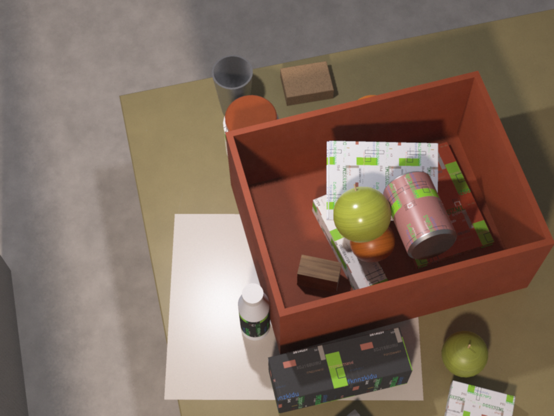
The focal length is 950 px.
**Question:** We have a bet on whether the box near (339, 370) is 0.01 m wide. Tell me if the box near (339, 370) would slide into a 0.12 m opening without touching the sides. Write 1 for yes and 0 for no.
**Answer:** 1

